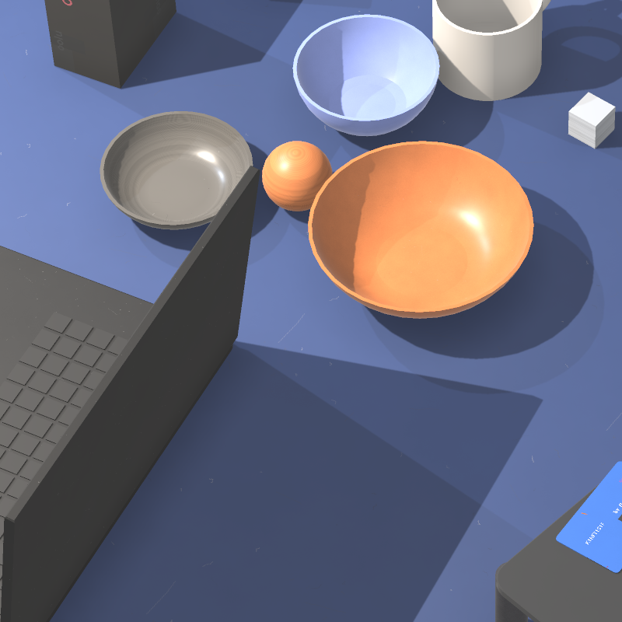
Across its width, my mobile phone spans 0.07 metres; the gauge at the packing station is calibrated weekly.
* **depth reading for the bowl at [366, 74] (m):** 2.7
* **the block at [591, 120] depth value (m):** 2.64
